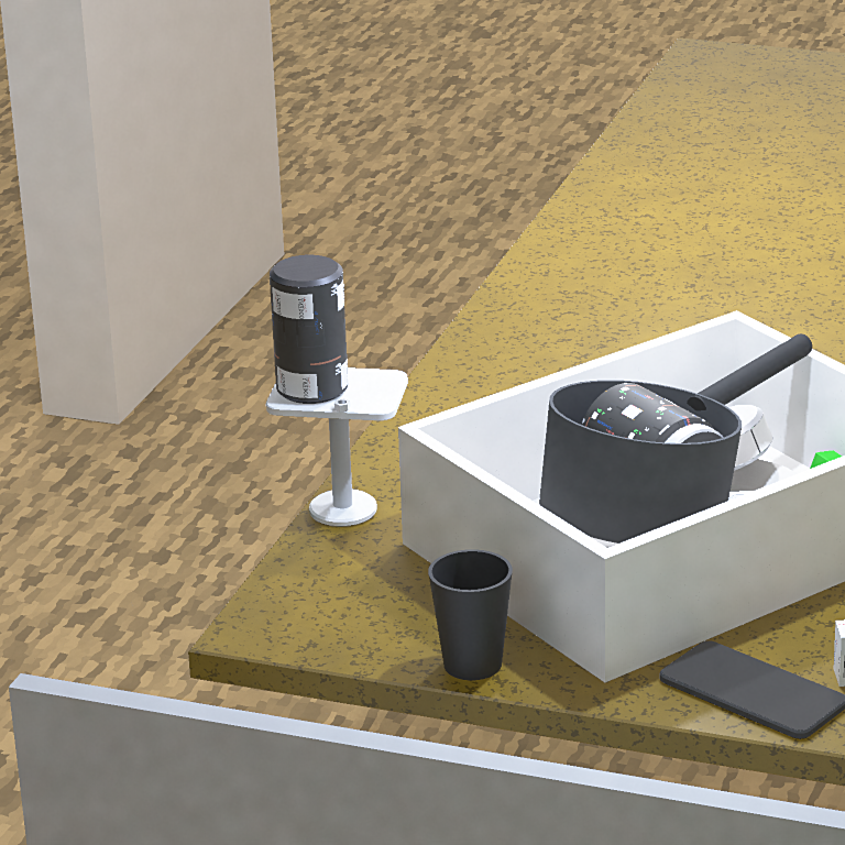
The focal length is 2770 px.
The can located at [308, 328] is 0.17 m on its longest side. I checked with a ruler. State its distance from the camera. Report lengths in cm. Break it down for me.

Physical size ≈ 17.0 cm, as given
Edge pixels: (305, 255), (312, 402)
Apparent size = √((312 - 305)² + (402 - 255)²) = 147 px
Depth = focal length · physical size / apparent size = 2770 · 17.0 / 147 = 320.3 cm
